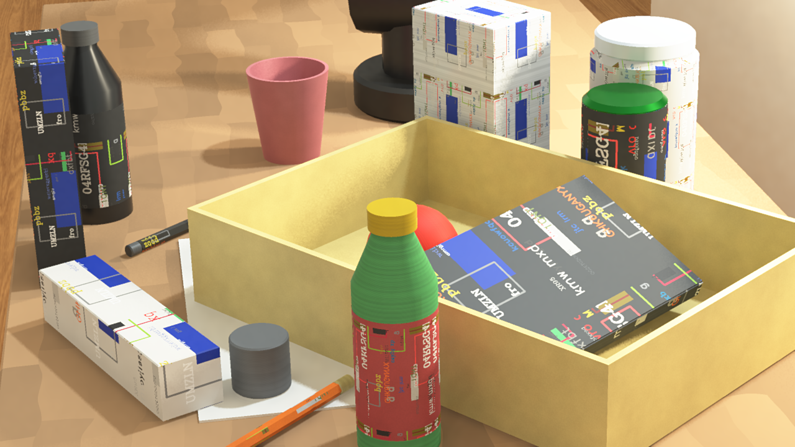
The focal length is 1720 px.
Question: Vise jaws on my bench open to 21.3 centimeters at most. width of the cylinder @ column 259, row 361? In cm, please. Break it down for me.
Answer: Distance from the camera ~ 113.5 cm
Endpoints: (230, 362), (289, 359)
Apparent size = sqrt((289 - 230)**2 + (362 - 359)**2) = 59 px
Actual size = distance from the camera * apparent size / focal length = 113.5 * 59 / 1720 = 3.9 cm
